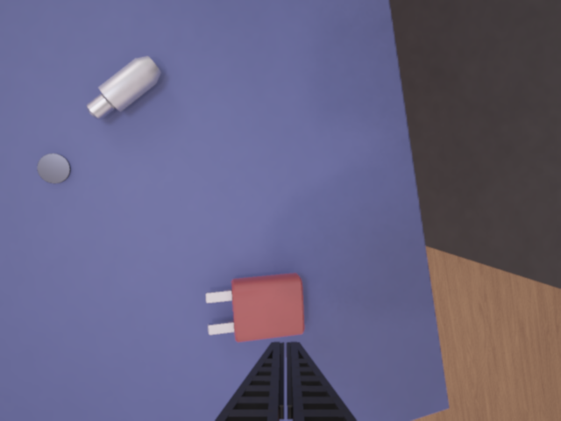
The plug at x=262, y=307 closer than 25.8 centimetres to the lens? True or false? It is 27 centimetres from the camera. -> False
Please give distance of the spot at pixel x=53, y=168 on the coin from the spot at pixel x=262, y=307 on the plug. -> Roughly 17.5 centimetres
